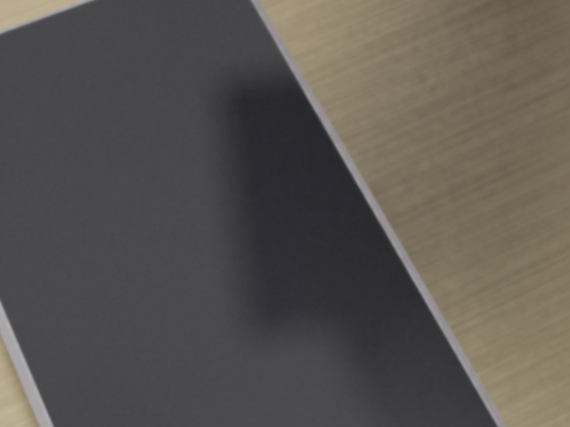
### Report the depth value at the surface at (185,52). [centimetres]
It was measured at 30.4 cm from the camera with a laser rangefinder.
30.4

